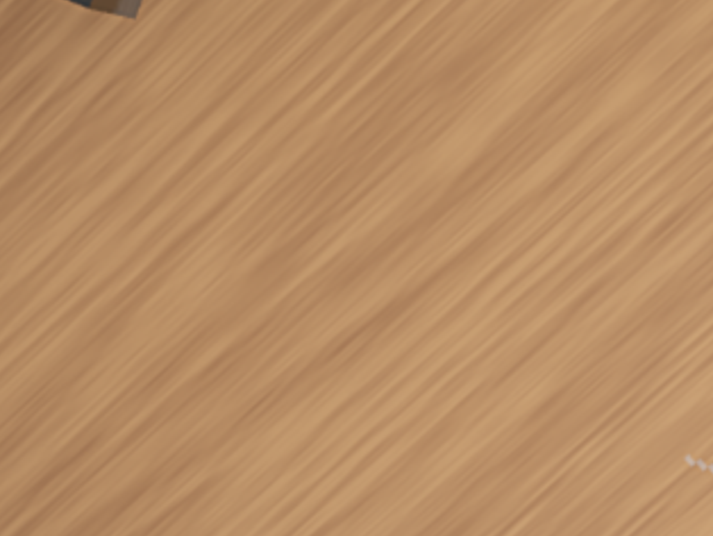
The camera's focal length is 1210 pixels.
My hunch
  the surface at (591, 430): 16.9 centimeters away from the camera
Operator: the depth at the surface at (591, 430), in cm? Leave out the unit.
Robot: 15.6
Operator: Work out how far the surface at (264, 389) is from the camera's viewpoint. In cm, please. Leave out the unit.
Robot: 15.4
